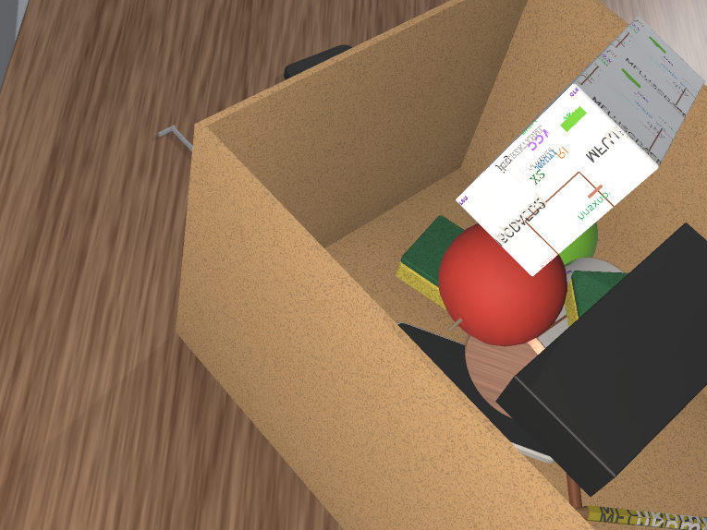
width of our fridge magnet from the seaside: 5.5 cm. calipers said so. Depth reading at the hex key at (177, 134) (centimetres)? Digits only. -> 88
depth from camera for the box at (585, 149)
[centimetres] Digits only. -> 54.1
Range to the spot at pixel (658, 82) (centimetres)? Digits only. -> 61.6
